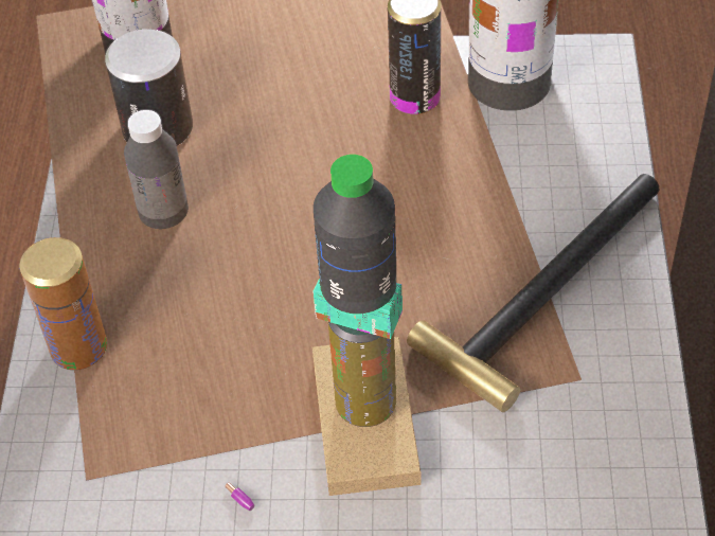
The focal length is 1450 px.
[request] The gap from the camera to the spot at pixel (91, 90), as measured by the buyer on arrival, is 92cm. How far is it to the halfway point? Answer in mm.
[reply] 460
